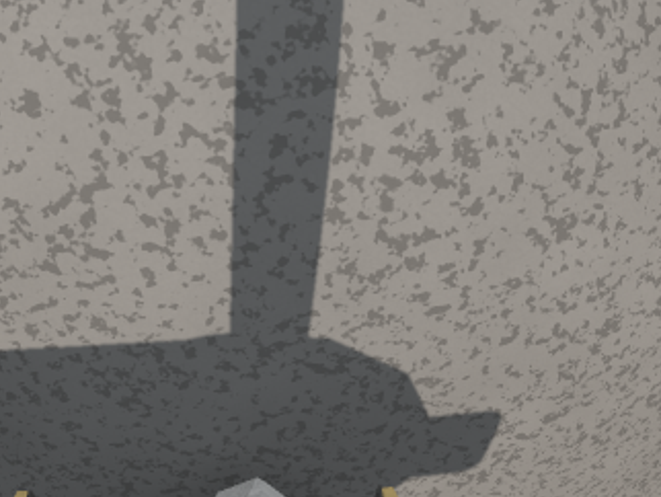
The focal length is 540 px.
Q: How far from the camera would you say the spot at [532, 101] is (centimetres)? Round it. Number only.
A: 8
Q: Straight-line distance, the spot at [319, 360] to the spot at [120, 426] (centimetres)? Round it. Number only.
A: 5
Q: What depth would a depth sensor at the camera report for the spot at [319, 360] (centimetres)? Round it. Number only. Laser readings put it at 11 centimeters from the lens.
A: 11
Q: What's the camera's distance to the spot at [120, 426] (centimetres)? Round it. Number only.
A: 11
